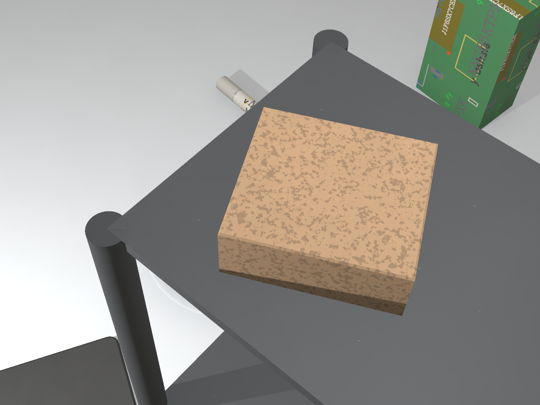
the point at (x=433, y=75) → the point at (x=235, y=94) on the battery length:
24 centimeters.
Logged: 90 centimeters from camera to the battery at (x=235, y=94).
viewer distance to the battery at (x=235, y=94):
90 centimeters.
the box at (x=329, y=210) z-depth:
29 centimeters.
